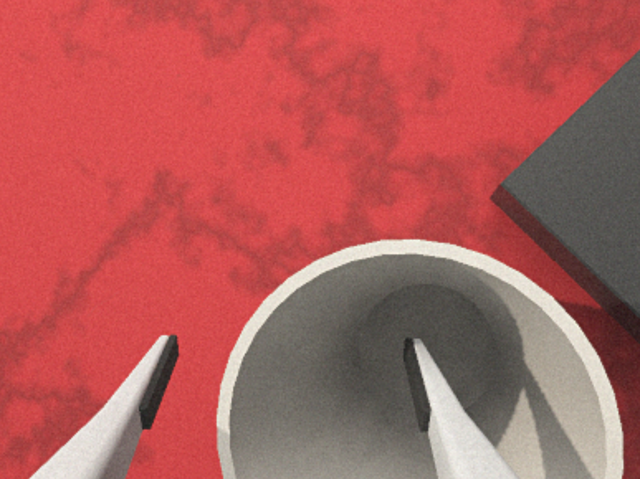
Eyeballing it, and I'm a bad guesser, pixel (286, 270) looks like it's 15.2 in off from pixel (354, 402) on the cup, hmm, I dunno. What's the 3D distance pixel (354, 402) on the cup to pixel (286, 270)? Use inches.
2.5
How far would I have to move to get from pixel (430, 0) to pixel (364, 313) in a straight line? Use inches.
5
